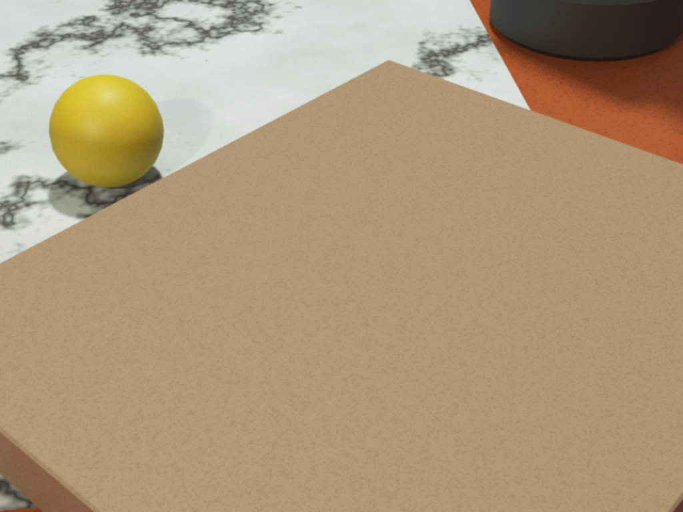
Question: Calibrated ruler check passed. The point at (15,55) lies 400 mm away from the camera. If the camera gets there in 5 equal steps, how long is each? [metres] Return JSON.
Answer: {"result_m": 0.08}

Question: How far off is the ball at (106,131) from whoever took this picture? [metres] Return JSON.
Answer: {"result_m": 0.295}

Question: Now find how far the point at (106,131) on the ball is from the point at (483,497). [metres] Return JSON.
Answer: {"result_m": 0.164}

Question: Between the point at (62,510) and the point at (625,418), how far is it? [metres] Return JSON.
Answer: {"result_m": 0.116}

